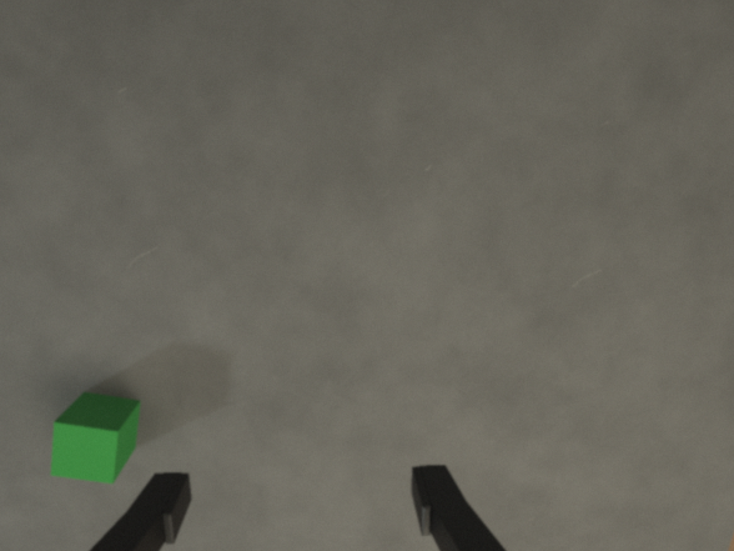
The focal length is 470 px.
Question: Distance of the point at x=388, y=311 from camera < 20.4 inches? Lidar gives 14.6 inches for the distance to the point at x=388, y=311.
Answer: yes

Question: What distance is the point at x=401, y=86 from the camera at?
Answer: 13 inches

